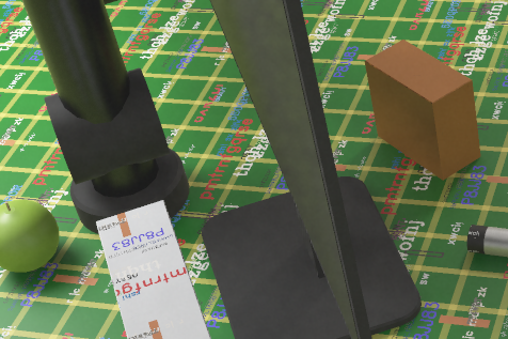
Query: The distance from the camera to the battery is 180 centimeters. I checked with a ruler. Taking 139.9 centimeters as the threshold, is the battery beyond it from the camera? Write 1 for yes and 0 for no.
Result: 1
